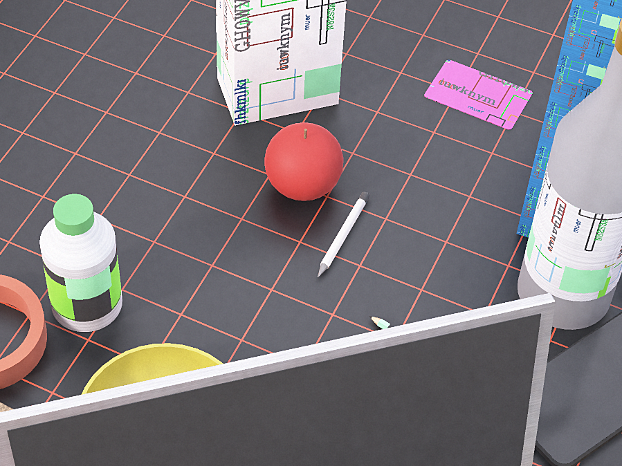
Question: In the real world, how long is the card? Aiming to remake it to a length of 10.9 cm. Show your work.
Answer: Depth: about 132.4 cm
Edge pixels: (436, 77), (521, 111)
Size in pixels = sqrt((521 - 436)^2 + (111 - 77)^2) = 92 px
Focal length: about 1450 px
True size = depth * size in pixels / focal length = 132.4 * 92 / 1450 = 8.4 cm
